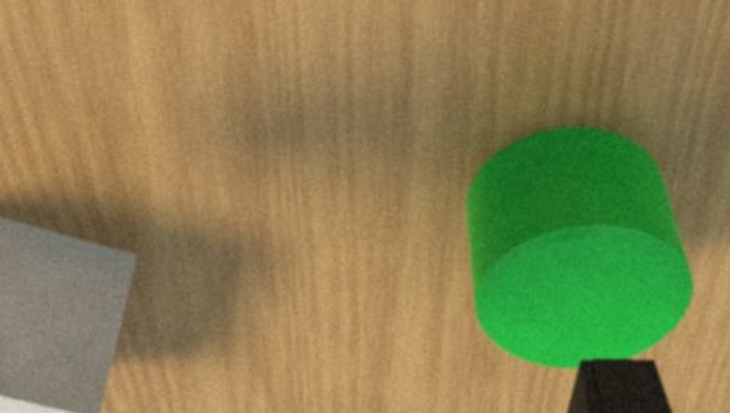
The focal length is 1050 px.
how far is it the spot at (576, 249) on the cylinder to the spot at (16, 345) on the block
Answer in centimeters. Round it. In the real scene, the spot at (576, 249) on the cylinder and the spot at (16, 345) on the block are separated by 8 centimetres, point to point.
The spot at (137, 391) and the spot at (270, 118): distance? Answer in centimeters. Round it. The segment joining the spot at (137, 391) and the spot at (270, 118) has a length of 8 centimetres.
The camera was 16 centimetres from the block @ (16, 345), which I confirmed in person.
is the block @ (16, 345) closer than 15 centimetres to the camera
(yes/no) no
